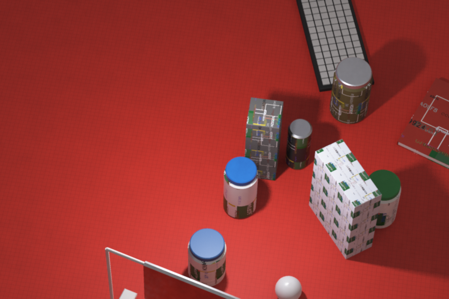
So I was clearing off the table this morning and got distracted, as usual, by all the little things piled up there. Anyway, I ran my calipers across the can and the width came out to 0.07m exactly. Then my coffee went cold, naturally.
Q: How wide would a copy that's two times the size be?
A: That would be 0.14m.
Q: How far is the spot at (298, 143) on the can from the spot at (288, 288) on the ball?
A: The straight-line distance between the spot at (298, 143) on the can and the spot at (288, 288) on the ball is 0.46m.
